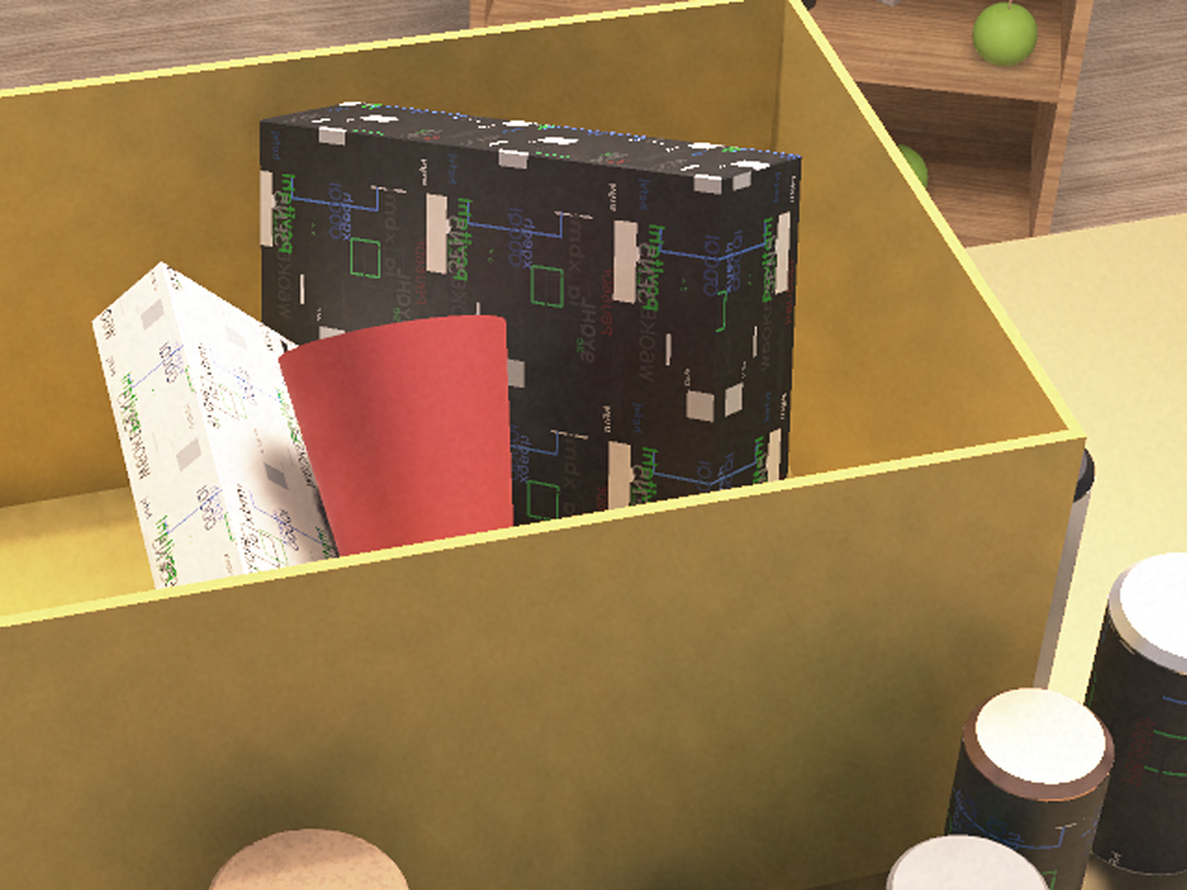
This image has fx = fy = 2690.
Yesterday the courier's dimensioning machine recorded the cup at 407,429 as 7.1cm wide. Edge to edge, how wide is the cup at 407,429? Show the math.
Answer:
Real span = 7.1 cm (given)
There's nothing to calculate: the width is 7.1 cm.
